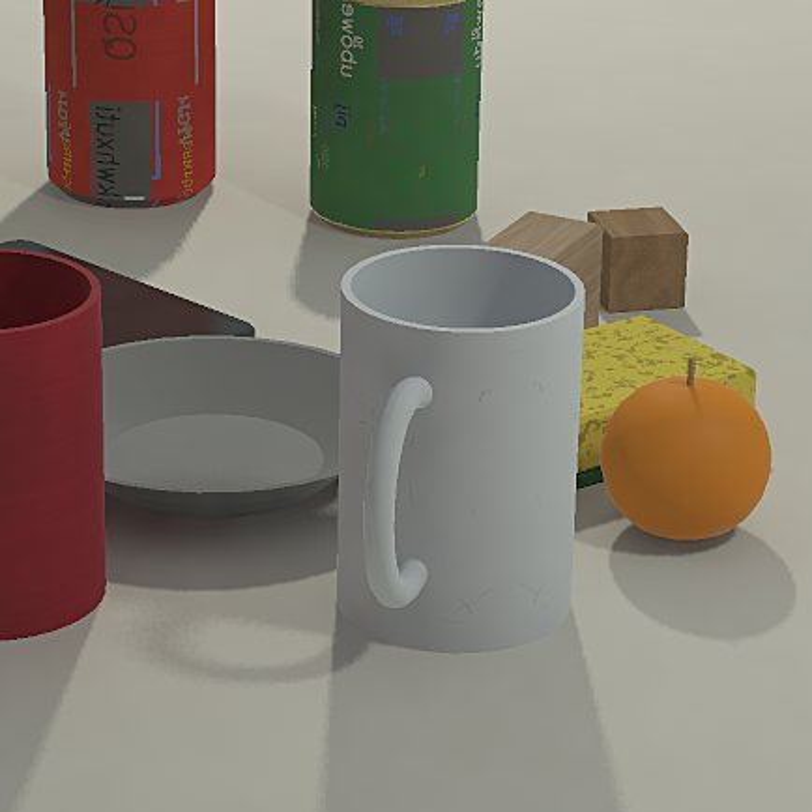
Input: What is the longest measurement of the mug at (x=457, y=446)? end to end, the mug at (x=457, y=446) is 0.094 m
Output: You said it's 0.094 m.
